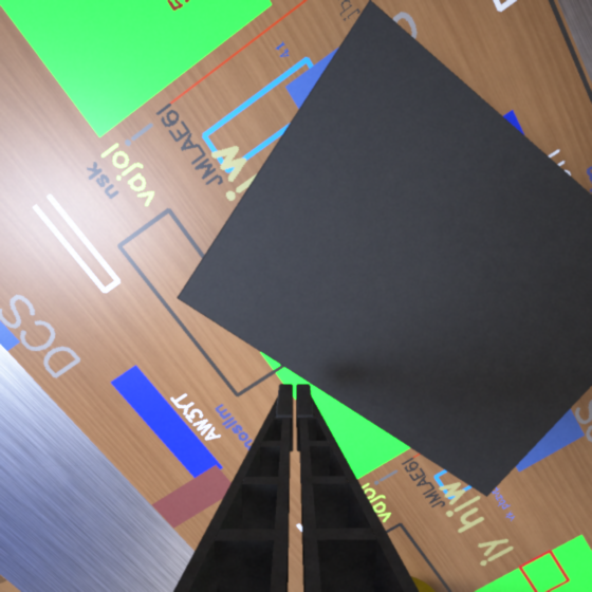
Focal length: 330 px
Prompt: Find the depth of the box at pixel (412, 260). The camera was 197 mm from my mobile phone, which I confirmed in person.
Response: 134 mm

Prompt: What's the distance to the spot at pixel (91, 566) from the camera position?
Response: 188 mm

